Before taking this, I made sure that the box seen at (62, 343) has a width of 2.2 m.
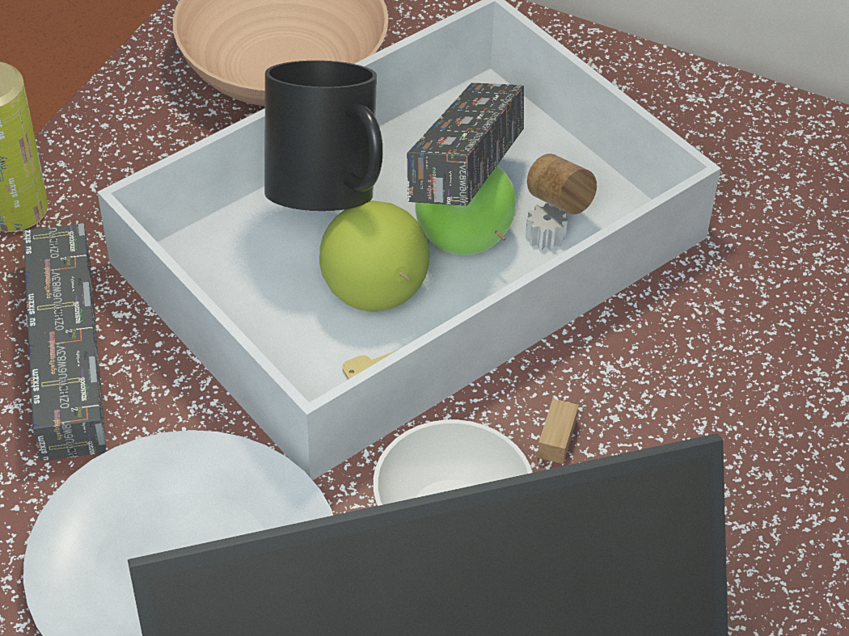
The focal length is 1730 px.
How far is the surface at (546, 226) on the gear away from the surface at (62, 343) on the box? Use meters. 0.37 m
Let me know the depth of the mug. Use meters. 1.22 m
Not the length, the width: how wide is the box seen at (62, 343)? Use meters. Roughly 0.05 m. The 2.2 m figure must have the wrong number or unit.
